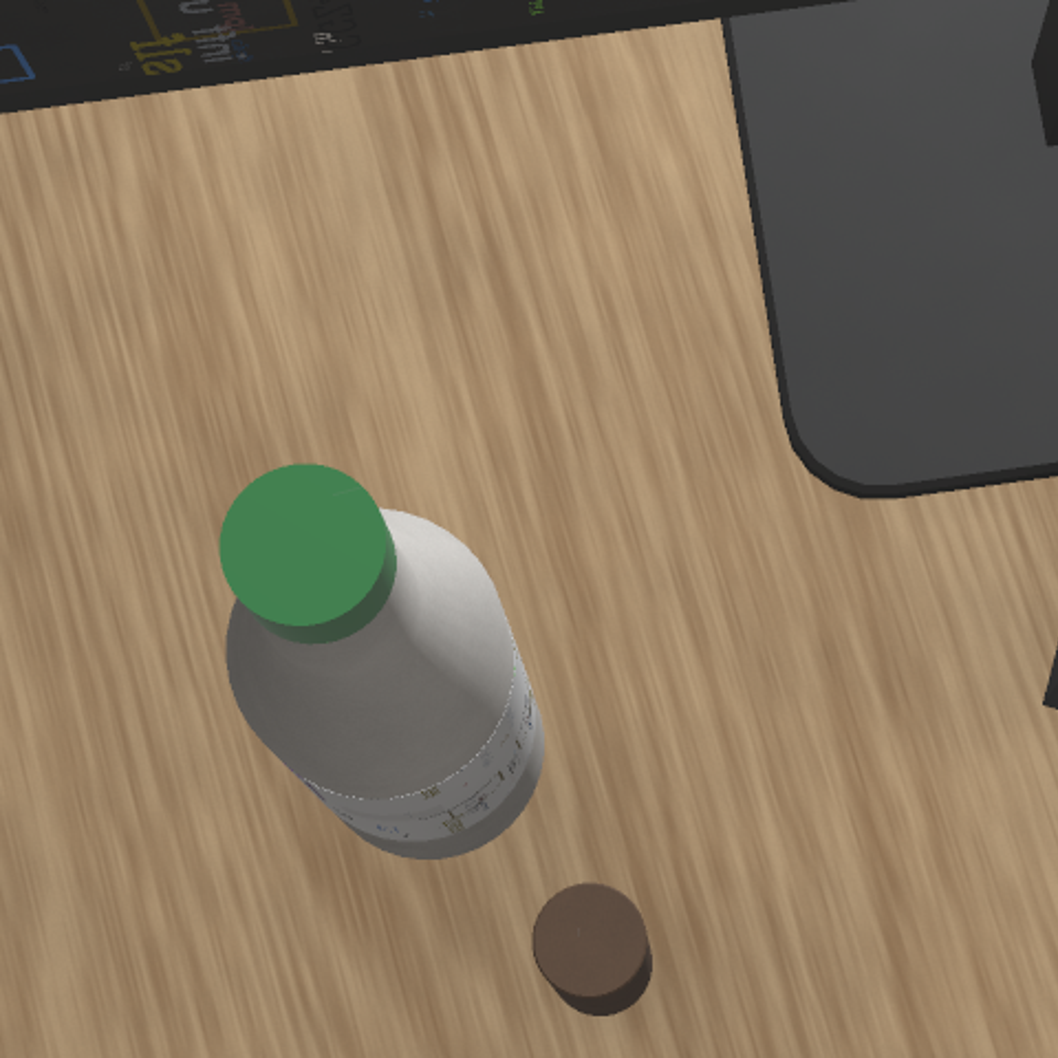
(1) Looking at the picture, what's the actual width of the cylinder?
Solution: Looks like 2.6cm.
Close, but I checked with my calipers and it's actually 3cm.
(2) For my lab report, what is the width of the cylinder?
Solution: According to the information above, 3cm.
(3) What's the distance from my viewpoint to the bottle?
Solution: It's 60.5cm away.
